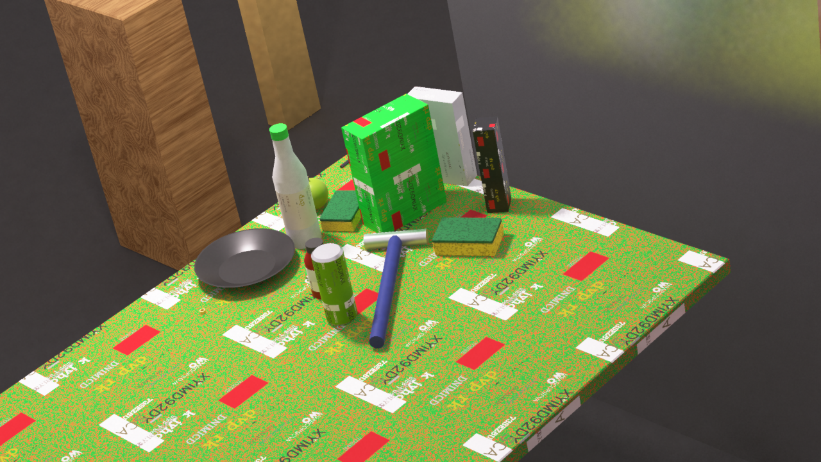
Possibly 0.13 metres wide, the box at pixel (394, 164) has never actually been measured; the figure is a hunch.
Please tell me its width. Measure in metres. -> 0.16 metres.
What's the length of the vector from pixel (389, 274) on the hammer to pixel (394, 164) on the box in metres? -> 0.21 metres.
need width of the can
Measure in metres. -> 0.05 metres.
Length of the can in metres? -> 0.14 metres.
